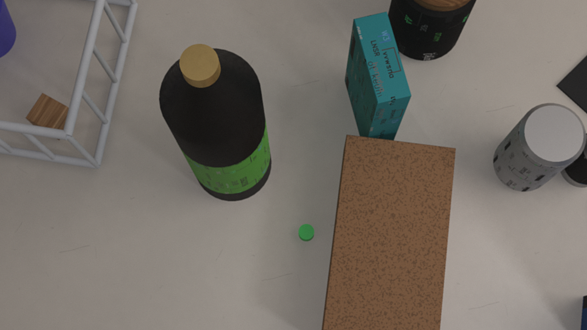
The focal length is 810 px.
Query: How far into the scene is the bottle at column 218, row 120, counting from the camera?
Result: 664 millimetres
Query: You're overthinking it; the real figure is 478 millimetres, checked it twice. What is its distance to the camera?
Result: 478 millimetres
